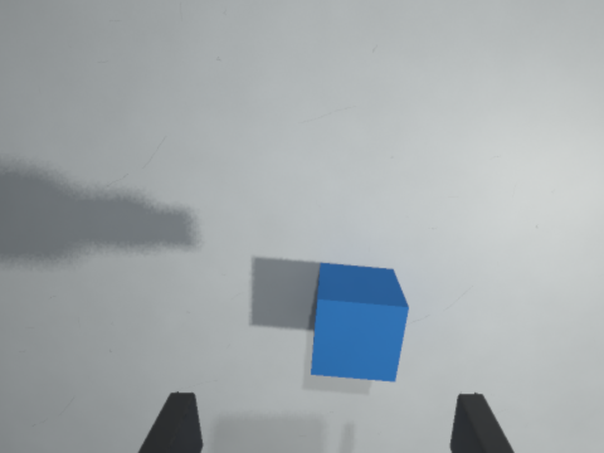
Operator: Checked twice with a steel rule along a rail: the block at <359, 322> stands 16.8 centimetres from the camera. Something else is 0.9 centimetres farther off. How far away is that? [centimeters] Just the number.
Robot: 17.7
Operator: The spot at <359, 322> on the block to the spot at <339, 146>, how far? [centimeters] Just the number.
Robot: 9.2
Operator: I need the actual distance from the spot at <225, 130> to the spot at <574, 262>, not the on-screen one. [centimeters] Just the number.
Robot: 21.4
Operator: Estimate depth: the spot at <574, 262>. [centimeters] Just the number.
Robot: 19.5
